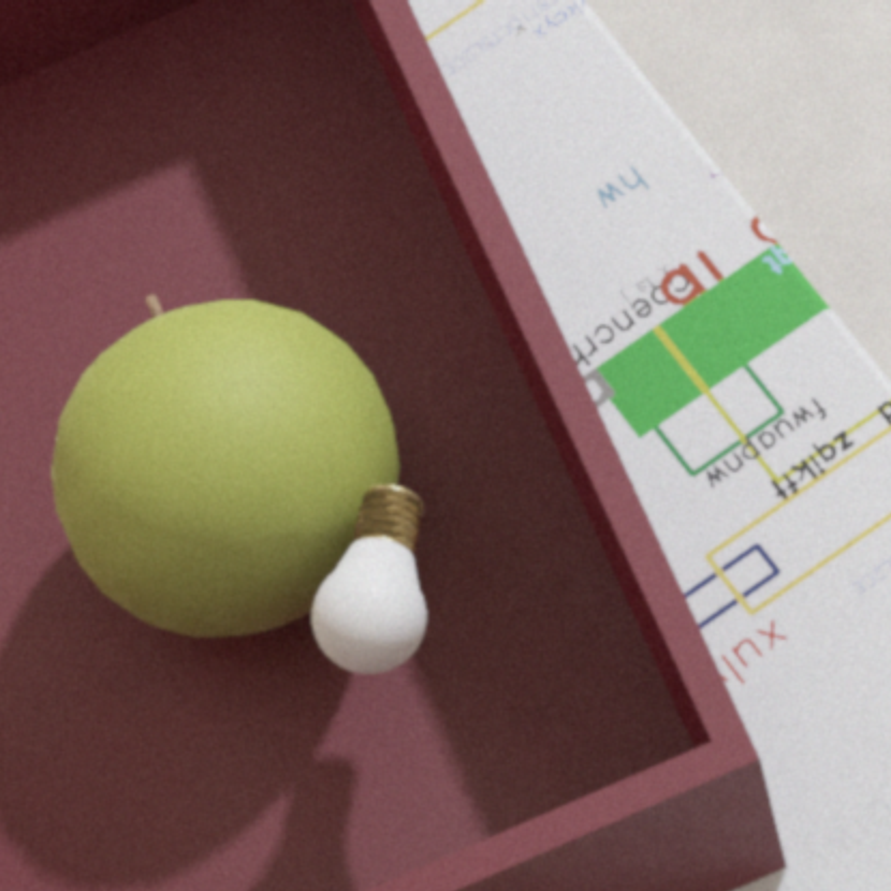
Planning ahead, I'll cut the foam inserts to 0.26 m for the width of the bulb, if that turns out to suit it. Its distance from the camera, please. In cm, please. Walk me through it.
Real size ≈ 1.9 cm
Edges: (327, 579), (415, 579)
Size in the image = 415 − 327 = 88 px
Focal length ≈ 6710 px
Depth = focal length × real size ÷ size in the image = 6710 × 1.9 ÷ 88 = 144.9 cm
